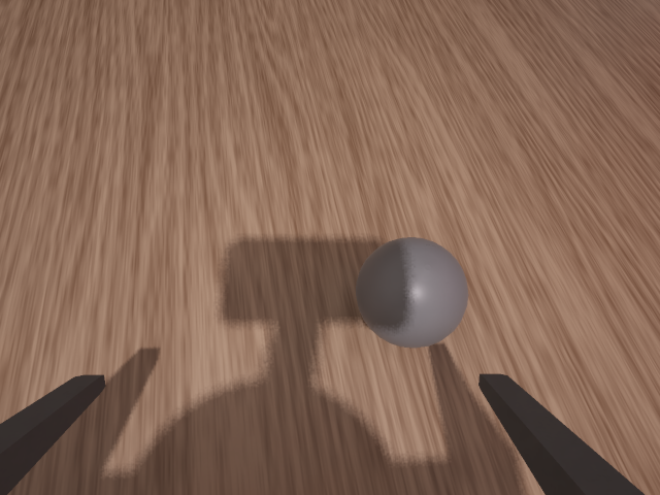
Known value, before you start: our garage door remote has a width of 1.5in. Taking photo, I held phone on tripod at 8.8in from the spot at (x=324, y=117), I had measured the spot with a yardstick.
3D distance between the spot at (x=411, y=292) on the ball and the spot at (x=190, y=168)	5.2in
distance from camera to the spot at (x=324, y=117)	8.8in
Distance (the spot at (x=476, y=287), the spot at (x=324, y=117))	5.1in
